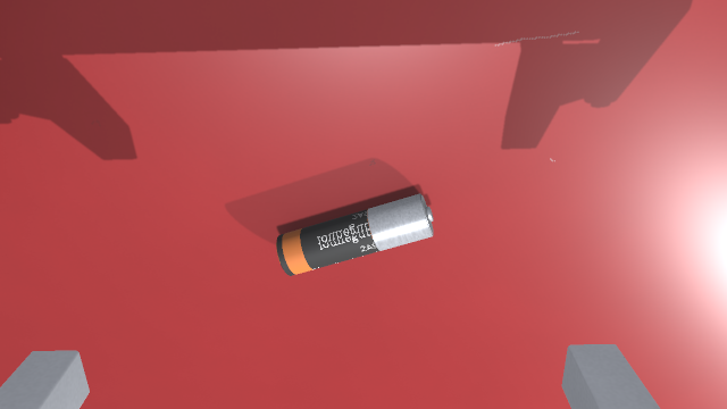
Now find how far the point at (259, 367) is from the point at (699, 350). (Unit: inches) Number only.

7.2

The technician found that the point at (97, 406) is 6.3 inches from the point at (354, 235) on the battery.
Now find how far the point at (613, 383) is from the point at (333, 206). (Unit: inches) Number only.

4.3

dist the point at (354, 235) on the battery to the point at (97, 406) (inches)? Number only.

6.3

